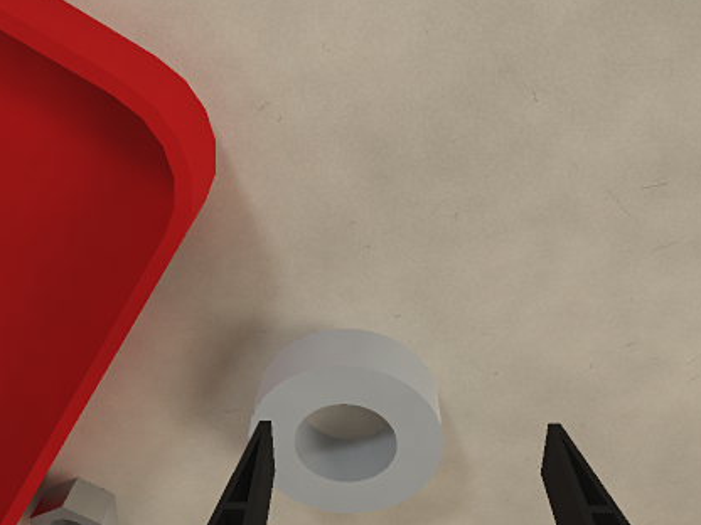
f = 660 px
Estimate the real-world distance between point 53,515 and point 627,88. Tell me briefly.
The segment joining point 53,515 and point 627,88 has a length of 23.1 centimetres.
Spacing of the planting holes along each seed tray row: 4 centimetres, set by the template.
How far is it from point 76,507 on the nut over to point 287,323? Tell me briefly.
The vector from point 76,507 on the nut to point 287,323 has a length of 10.5 centimetres.
